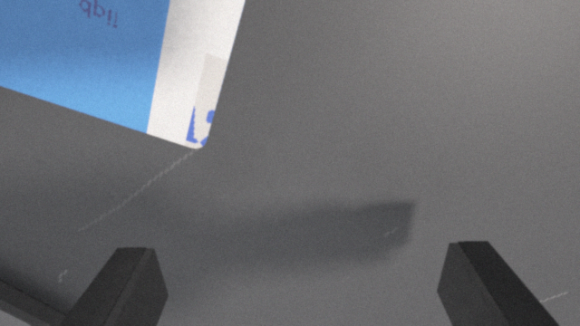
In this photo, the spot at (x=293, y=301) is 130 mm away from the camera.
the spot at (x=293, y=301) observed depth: 130 mm
